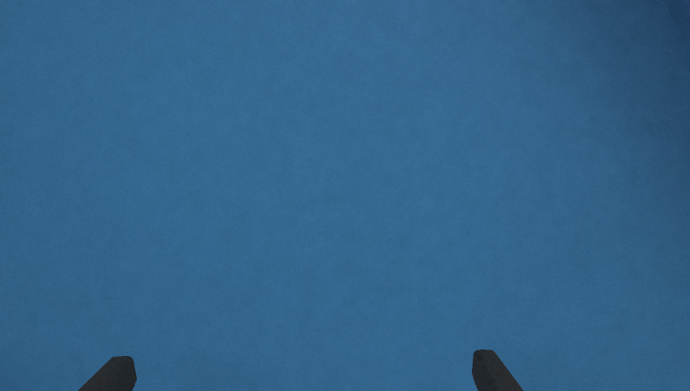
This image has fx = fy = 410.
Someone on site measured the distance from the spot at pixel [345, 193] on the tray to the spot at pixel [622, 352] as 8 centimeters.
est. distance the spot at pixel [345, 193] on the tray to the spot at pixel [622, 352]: 8 centimeters
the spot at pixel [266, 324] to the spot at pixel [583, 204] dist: 8 centimeters
